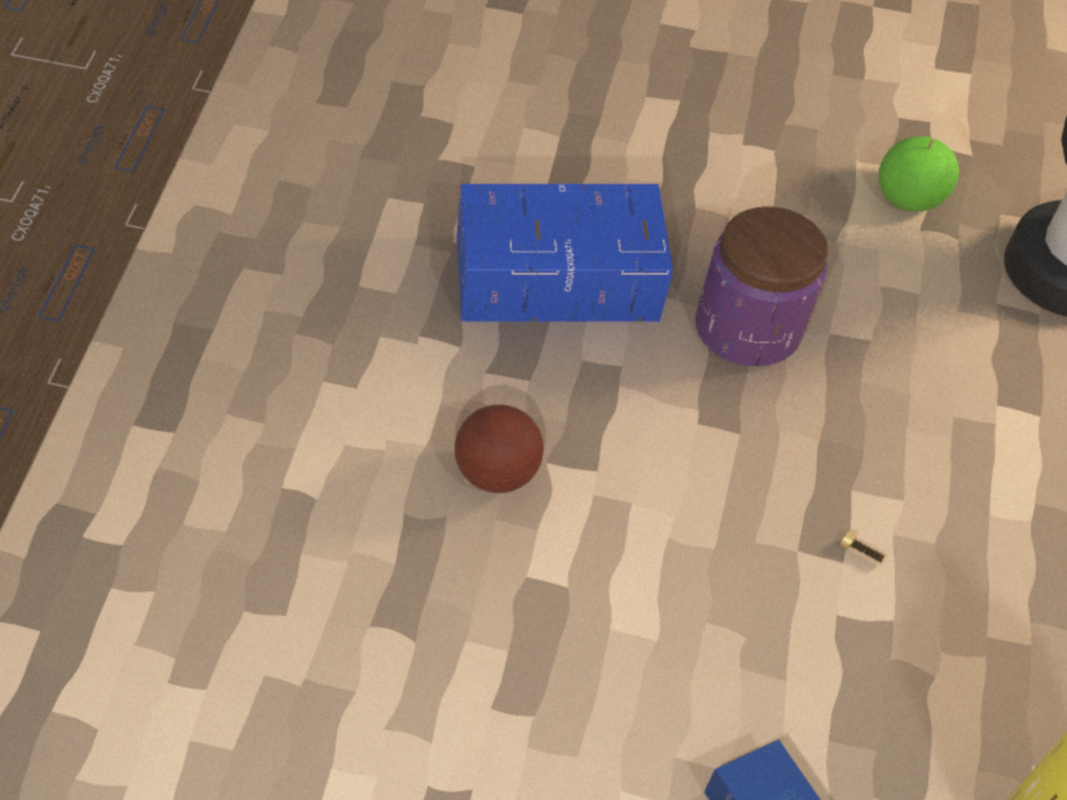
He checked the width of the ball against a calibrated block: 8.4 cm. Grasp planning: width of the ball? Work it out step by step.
Actual span ~ 8.4 cm (from the question)
Answer: 8.4 cm
